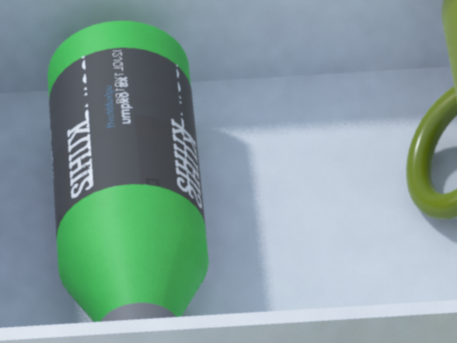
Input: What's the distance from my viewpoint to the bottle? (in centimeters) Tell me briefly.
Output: I'd estimate 111.4 cm.
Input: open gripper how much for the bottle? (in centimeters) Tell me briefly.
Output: My estimate is 5.5 cm.
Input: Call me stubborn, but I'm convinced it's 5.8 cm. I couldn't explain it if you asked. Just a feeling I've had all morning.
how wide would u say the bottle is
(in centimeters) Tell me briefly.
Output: 5.5 cm, roughly.
